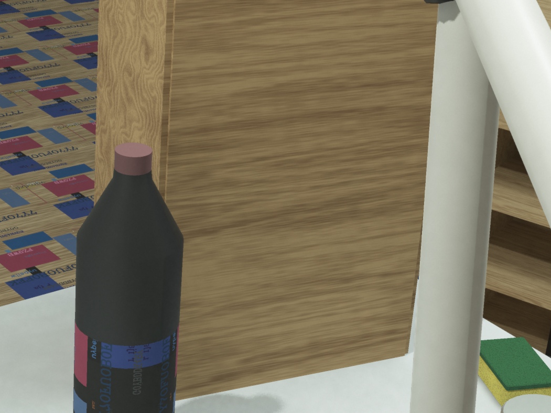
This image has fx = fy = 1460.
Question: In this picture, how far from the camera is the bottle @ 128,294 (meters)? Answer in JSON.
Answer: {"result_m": 1.176}

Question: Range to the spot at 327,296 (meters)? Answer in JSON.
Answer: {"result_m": 1.442}

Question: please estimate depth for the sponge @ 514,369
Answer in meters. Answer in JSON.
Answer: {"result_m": 1.457}

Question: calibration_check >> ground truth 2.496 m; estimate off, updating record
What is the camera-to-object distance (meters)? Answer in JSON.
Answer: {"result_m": 2.496}

